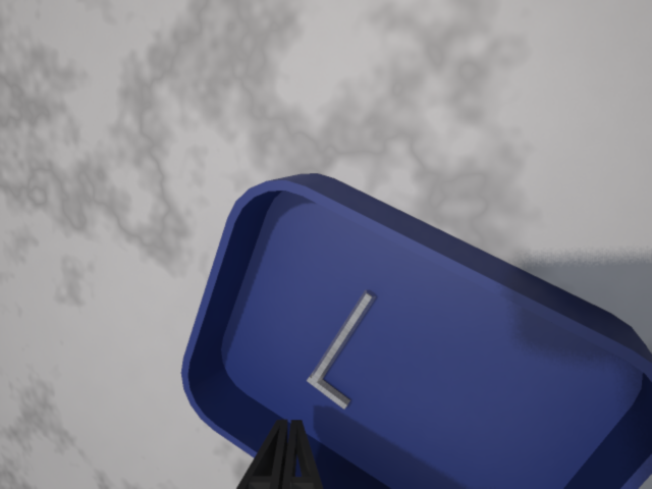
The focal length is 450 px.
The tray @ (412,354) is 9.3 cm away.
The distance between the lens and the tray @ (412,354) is 9.3 cm.
